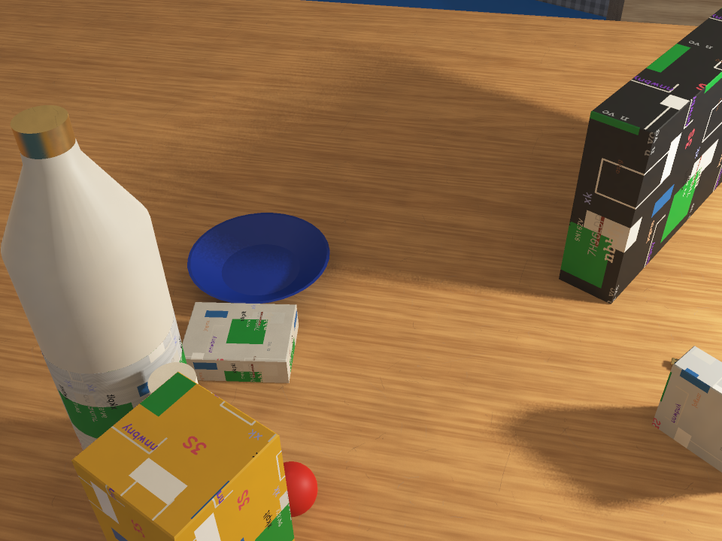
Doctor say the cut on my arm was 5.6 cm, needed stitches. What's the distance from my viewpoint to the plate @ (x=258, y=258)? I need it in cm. 81
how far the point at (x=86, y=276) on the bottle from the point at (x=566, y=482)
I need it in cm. 38.7
